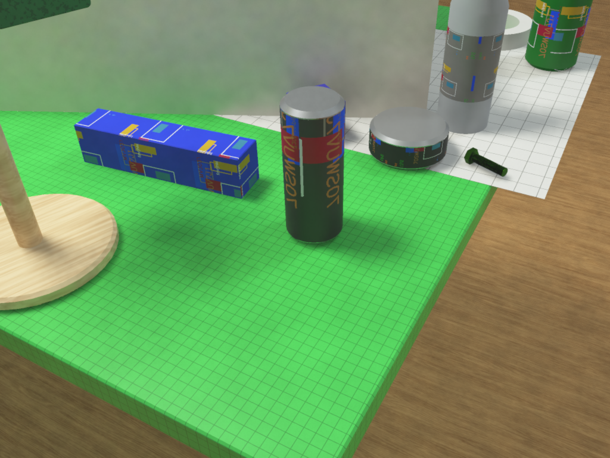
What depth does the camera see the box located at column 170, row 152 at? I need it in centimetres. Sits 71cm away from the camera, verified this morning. 71
